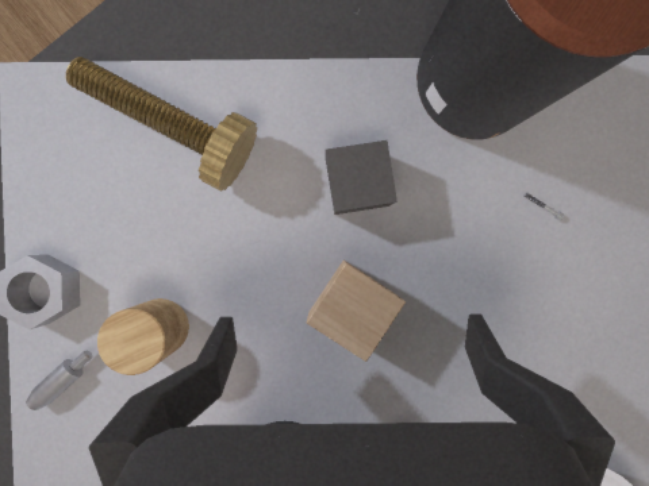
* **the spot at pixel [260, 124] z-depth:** 0.25 m.
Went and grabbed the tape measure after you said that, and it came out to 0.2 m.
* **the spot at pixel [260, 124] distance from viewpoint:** 0.2 m.
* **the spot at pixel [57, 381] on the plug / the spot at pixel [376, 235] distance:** 0.144 m.
